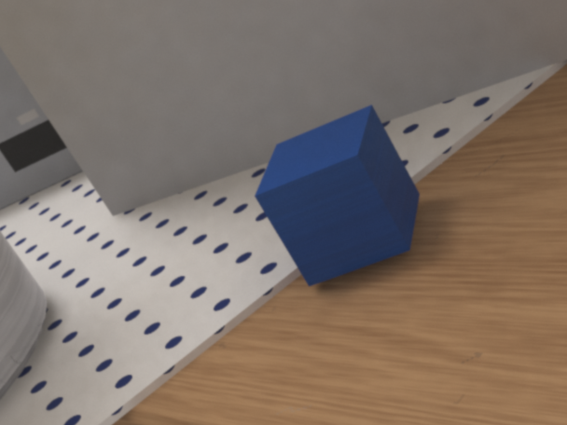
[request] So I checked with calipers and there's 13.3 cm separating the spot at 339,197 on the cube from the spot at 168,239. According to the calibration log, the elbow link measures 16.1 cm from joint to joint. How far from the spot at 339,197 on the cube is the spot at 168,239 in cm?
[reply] 13.3 cm.
